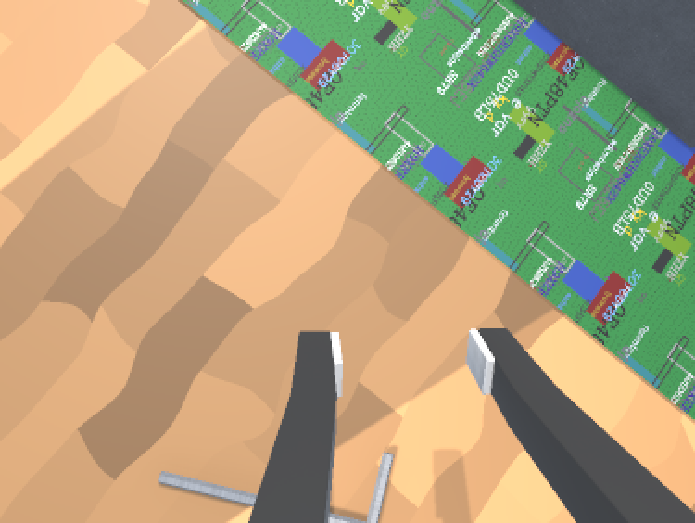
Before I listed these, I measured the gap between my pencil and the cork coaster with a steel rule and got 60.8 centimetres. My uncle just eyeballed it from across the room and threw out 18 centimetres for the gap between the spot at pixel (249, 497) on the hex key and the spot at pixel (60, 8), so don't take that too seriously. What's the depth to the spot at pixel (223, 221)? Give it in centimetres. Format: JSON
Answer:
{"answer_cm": 21.1}
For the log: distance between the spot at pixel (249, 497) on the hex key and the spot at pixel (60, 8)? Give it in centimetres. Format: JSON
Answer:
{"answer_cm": 19.2}
